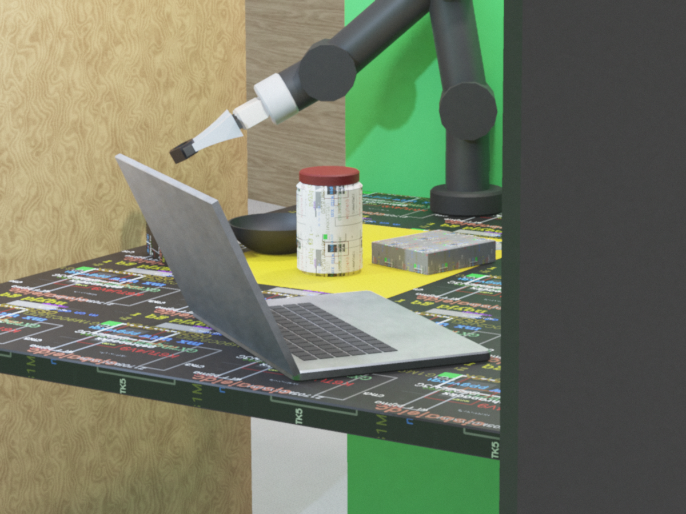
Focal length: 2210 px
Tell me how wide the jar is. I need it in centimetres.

Around 8 cm

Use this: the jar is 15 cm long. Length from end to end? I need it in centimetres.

15 cm

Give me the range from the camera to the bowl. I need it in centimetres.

Around 305 cm

